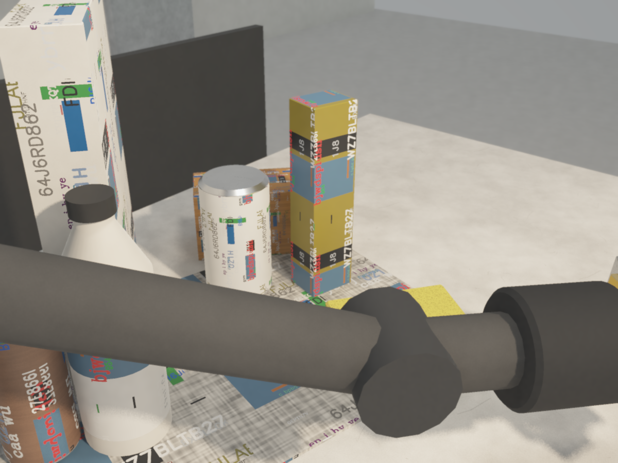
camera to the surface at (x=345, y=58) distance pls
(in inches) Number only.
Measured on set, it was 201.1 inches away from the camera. 201.1
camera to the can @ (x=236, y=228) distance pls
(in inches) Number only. 30.1
